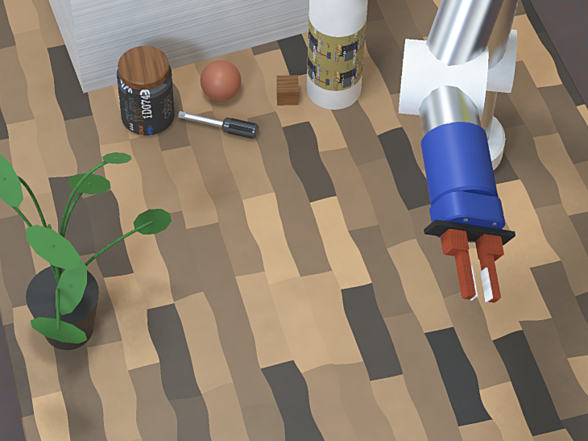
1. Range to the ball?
I'd say 2.11 m.
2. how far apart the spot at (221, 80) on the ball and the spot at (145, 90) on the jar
They're about 0.12 m apart.
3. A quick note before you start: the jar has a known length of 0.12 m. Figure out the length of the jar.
It's 0.12 m long.
